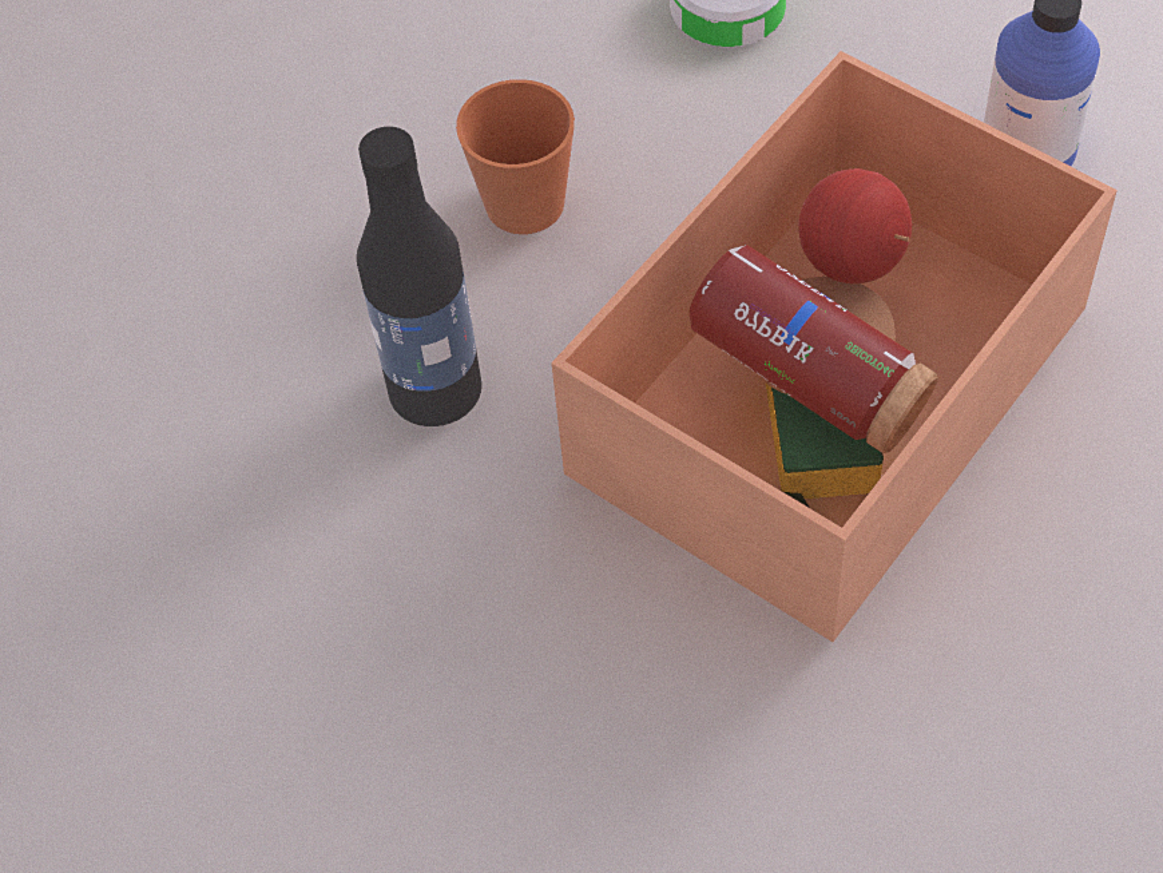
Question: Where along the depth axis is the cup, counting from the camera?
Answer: The depth of the cup is 1.321 m.

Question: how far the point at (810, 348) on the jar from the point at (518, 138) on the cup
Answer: The Euclidean distance from the point at (810, 348) on the jar to the point at (518, 138) on the cup measures 0.306 m.

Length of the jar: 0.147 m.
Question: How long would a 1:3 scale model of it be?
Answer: Going by the figure you gave, it's 0.049 m.

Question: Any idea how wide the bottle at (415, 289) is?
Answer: The true width of the bottle at (415, 289) is 0.058 m.

